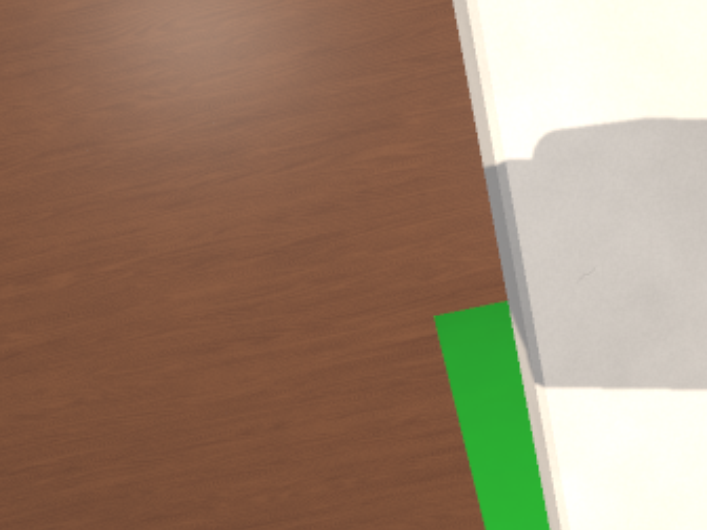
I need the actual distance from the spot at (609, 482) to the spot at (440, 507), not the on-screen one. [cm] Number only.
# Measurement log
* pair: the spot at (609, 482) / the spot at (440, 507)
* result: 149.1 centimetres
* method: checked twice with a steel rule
149.1
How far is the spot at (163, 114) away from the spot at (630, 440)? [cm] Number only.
129
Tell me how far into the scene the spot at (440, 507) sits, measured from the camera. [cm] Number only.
172
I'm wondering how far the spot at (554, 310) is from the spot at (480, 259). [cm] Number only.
128.7
